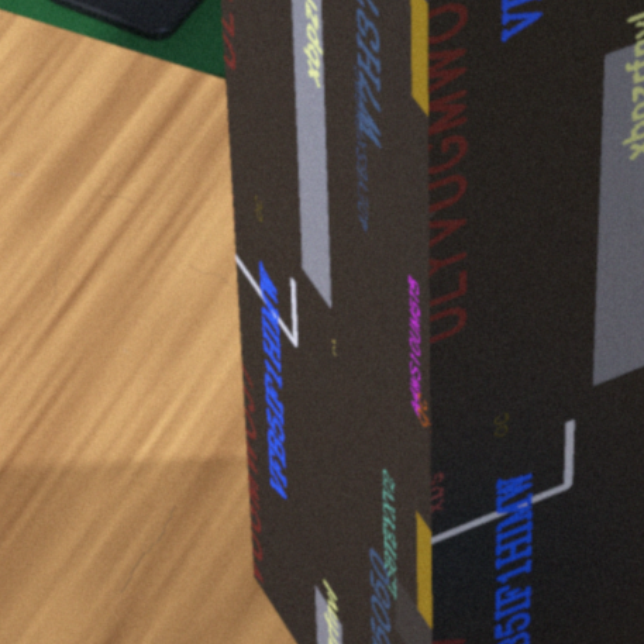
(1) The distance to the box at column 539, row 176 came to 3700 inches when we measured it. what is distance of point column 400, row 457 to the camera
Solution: 23.6 inches
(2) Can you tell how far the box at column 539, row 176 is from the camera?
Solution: That 3700 inches doesn't fit this picture. I'd estimate 21.8 inches.
